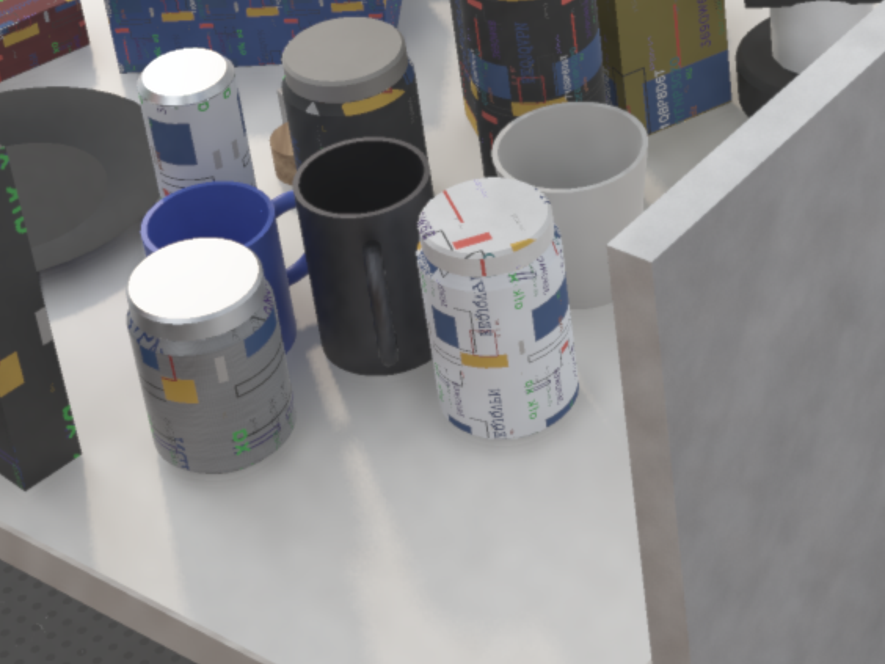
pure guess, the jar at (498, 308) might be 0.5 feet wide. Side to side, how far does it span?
About 0.2 feet.
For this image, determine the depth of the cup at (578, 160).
About 5.1 feet.
